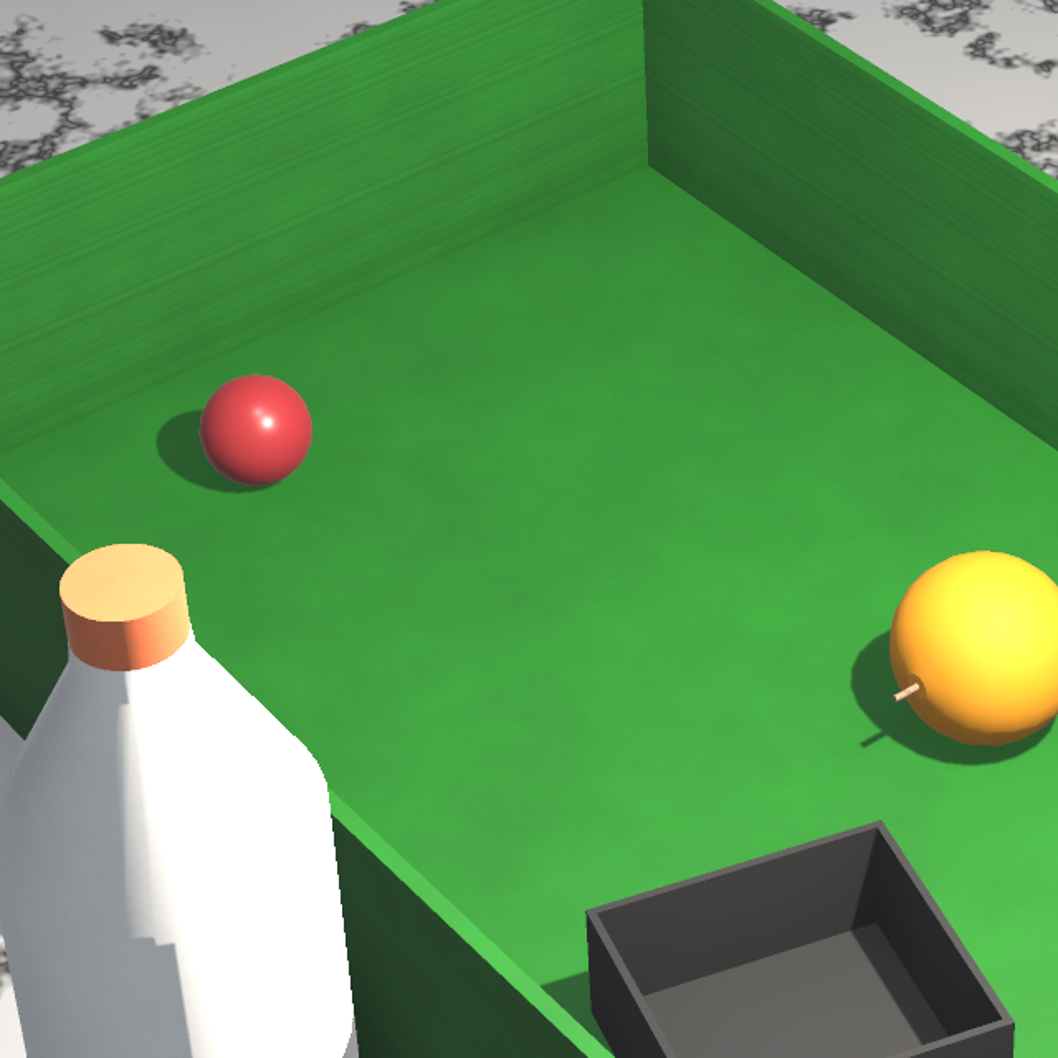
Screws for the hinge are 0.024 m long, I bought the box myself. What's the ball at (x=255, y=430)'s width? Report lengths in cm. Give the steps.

Depth ≈ 141.9 cm
Edge pixels: (200, 429), (311, 429)
Size in the image = 311 - 200 = 111 px
Focal length ≈ 3730 px
Real size = depth * size in the image / focal length = 141.9 * 111 / 3730 = 4.2 cm
